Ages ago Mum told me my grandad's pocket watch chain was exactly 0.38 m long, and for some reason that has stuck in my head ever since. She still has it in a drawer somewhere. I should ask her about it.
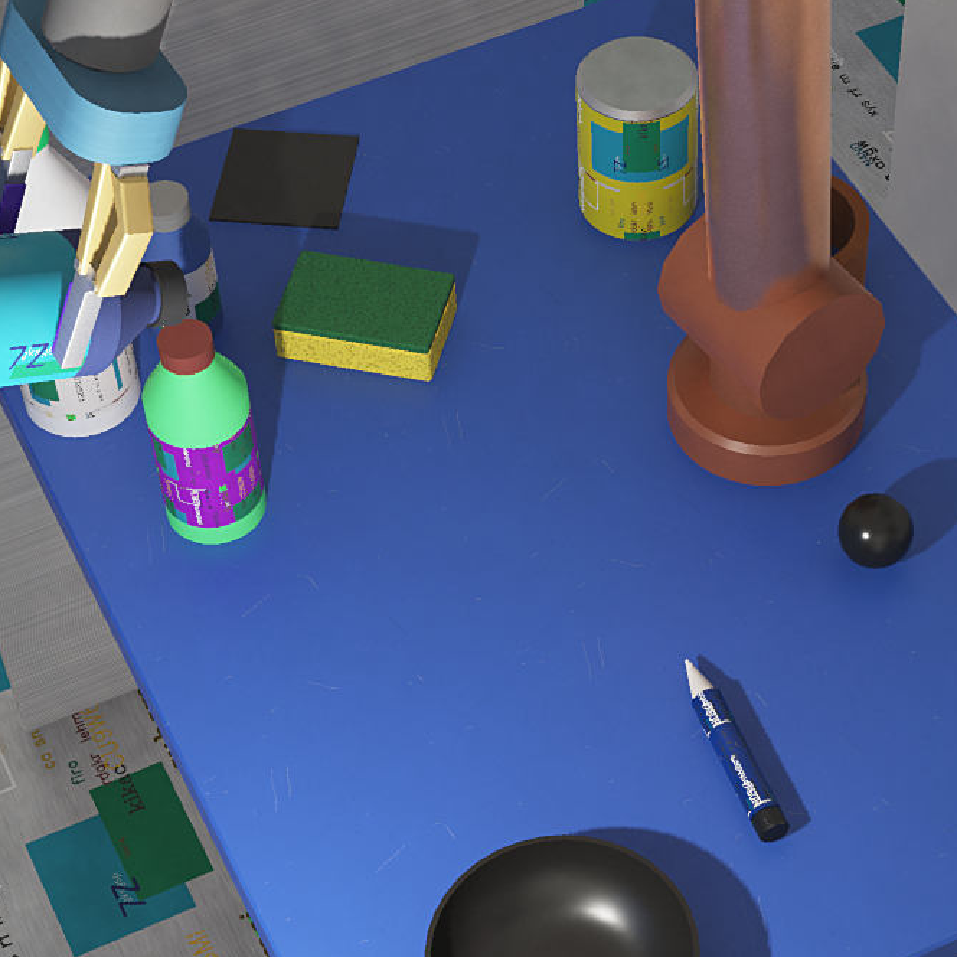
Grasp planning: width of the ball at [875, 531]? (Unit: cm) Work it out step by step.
Depth ≈ 157.6 cm
Edge pixels: (838, 531), (913, 531)
Size in the image = 913 − 838 = 75 px
Focal length ≈ 2820 px
Physical size = depth × size in the image ÷ focal length = 157.6 × 75 ÷ 2820 = 4.2 cm
